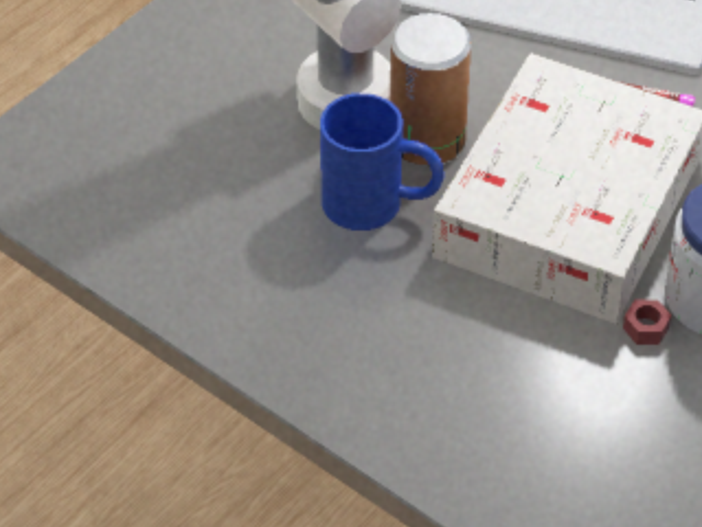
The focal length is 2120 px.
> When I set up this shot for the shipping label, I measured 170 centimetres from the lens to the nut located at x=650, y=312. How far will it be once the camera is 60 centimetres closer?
110 centimetres
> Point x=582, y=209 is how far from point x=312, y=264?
23 centimetres
